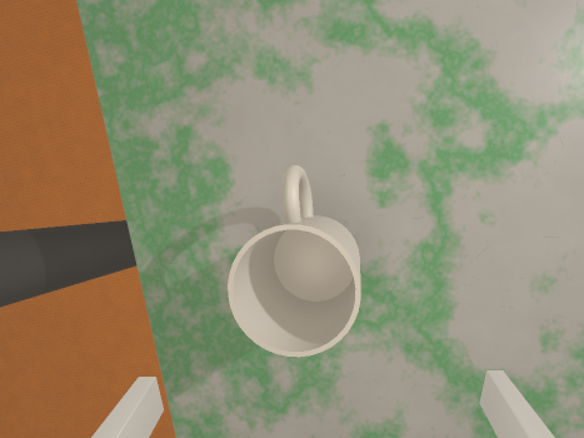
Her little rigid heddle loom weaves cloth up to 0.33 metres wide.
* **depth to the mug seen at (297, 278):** 0.258 metres
